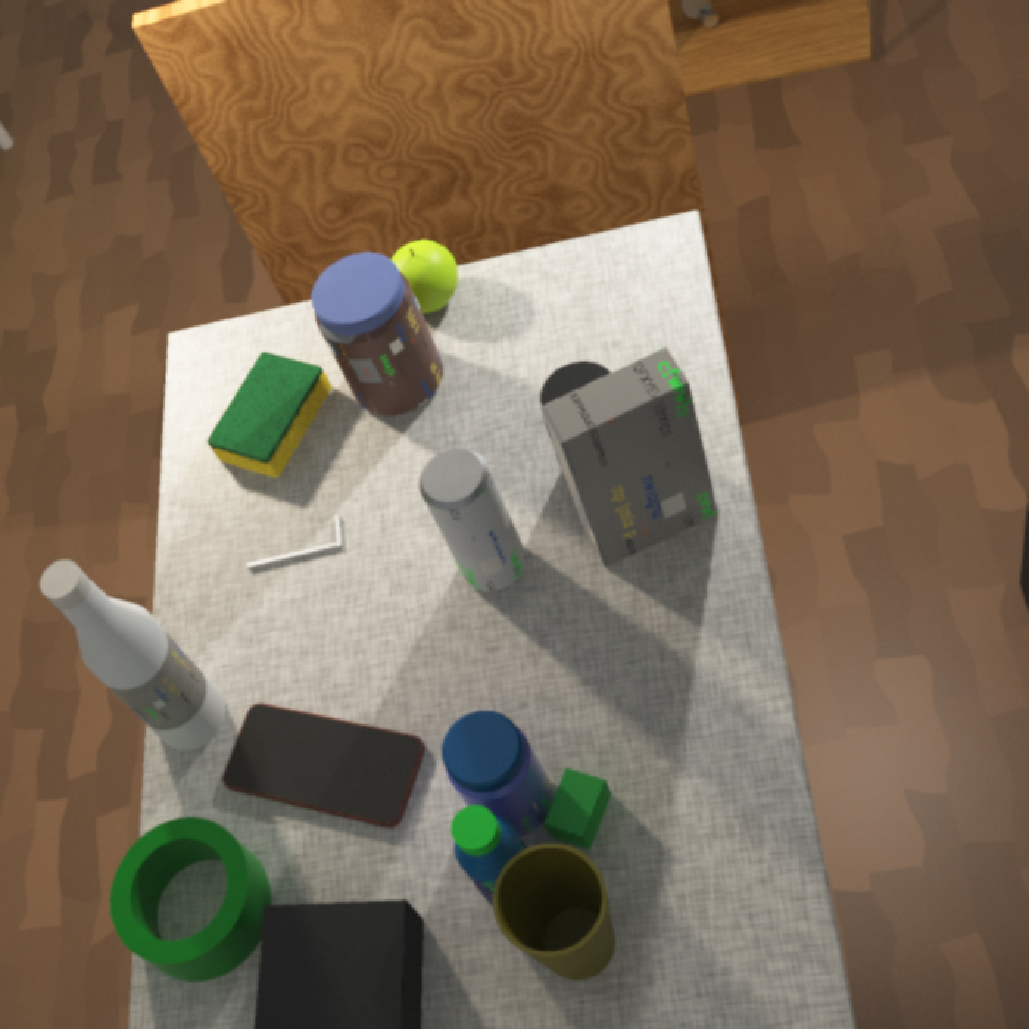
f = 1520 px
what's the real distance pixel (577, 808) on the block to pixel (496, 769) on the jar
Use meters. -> 0.084
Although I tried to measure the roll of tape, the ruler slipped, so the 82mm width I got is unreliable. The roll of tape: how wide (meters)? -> 0.117
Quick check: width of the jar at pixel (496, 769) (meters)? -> 0.057
